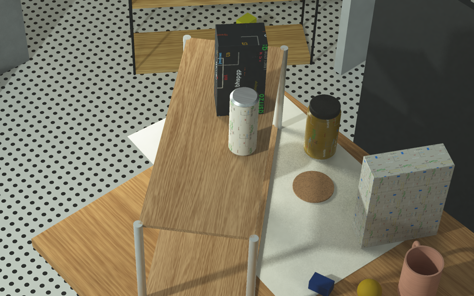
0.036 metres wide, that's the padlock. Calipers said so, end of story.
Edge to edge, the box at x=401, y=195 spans 0.2 metres.
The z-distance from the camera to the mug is 2 metres.
